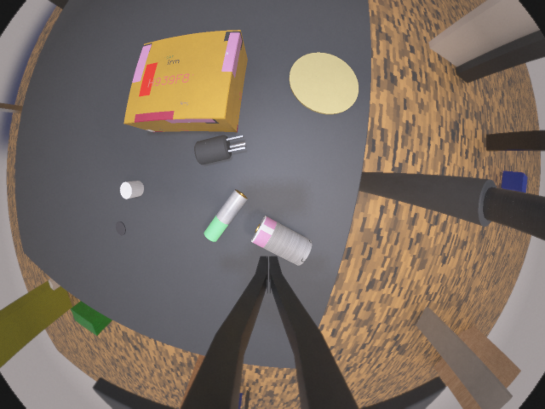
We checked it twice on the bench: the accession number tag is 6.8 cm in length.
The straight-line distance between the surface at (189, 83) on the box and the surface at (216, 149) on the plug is 7.4 cm.
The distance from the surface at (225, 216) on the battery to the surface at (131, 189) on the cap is 12.6 cm.
